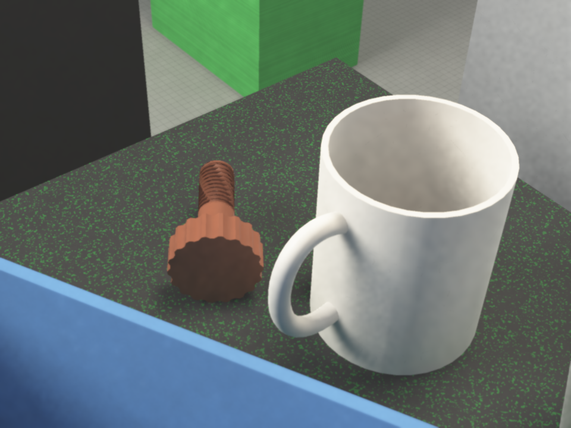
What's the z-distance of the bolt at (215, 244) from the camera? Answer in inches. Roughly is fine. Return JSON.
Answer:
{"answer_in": 17}
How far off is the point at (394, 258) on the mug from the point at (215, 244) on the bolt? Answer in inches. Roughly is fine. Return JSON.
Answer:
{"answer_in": 4}
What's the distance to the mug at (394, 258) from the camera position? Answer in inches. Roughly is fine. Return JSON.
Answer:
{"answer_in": 15}
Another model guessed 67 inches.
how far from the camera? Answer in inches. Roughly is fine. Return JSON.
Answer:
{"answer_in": 15}
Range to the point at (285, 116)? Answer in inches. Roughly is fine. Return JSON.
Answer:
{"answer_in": 23}
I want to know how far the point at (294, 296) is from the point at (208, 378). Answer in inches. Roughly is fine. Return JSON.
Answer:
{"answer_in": 7}
